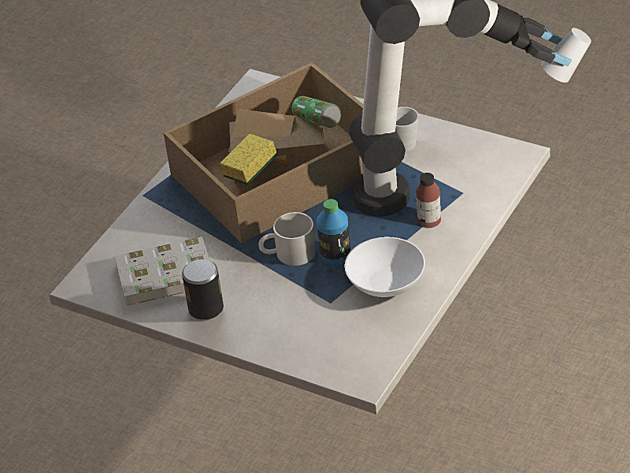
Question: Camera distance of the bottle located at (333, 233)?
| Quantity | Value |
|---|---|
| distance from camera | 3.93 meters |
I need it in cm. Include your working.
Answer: Depth = 393.0 cm (your figure)
Answer: 393.0 cm
